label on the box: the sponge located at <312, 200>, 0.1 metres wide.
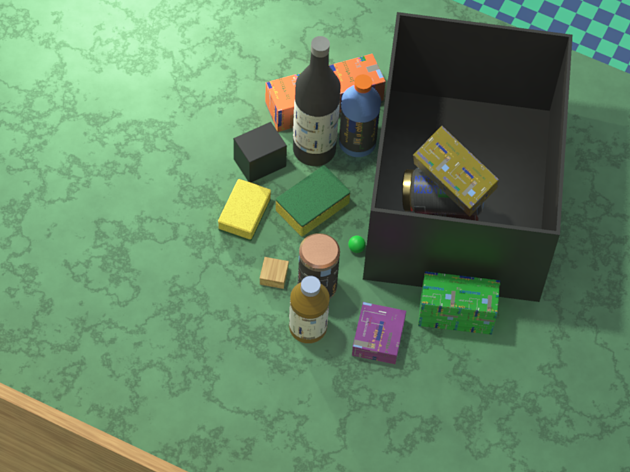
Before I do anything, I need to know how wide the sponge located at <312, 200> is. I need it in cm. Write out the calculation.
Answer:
Actual size ≈ 10.0 cm (from the question)
So the width is 10.0 cm.
